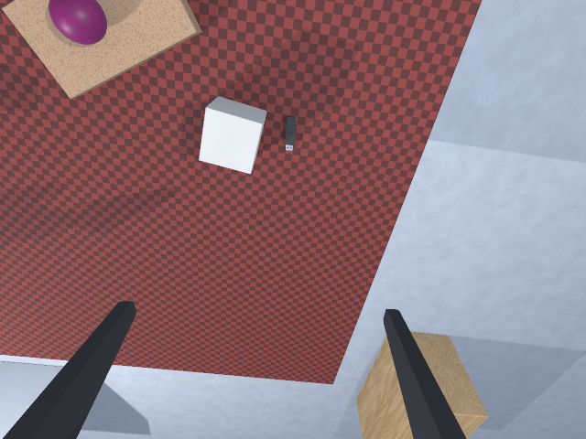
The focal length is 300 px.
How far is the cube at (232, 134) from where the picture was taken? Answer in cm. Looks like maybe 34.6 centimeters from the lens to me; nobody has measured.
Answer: 29.1
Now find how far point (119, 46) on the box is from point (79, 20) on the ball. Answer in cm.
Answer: 4.3
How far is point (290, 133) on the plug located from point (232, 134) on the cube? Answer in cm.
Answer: 7.4
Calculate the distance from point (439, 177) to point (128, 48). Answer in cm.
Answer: 99.2
